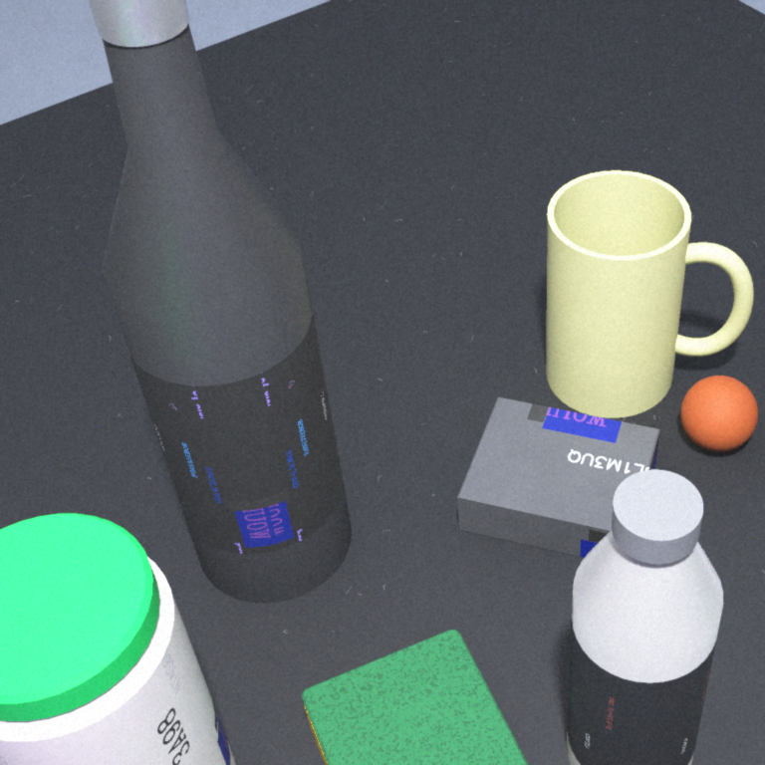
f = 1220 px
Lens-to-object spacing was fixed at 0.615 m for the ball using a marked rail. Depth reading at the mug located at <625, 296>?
0.597 m

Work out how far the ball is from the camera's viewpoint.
0.615 m

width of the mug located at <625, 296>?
0.105 m

